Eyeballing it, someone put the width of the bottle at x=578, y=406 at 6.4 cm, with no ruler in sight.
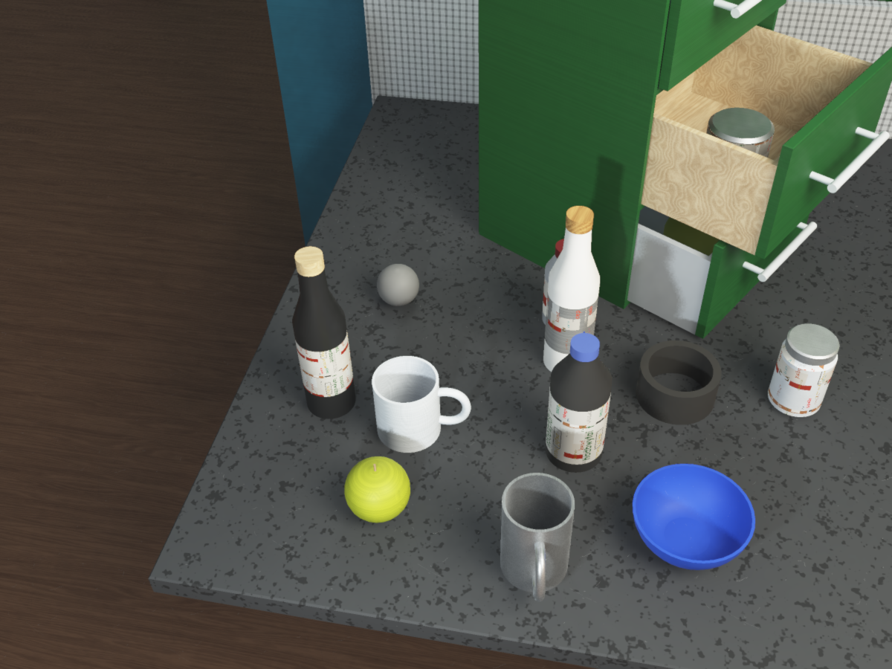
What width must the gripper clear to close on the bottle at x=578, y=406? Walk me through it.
Distance ≈ 105.5 cm
Edge pixels: (549, 399), (608, 405)
Size in pixels = sqrt((608 - 549)^2 + (405 - 399)^2) = 59 px
Focal length ≈ 980 px
Physical size = distance * size in pixels / focal length = 105.5 * 59 / 980 = 6.4 cm
